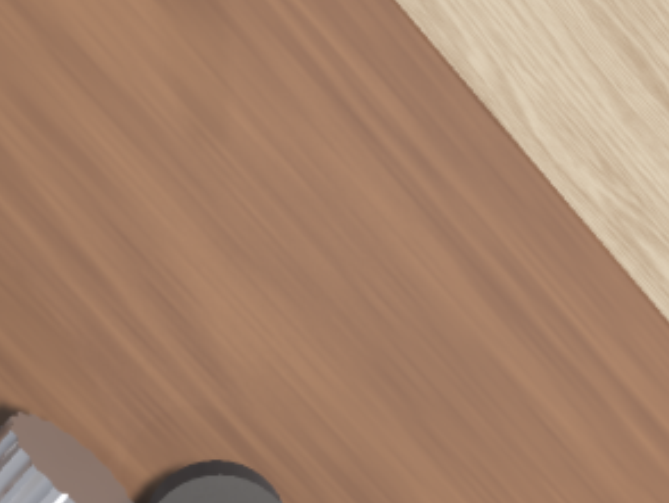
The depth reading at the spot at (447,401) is 27 cm.
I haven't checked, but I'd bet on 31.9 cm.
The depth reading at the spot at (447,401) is 27 cm.
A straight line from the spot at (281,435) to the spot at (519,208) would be 10.3 cm long.
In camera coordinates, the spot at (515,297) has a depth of 27.2 cm.
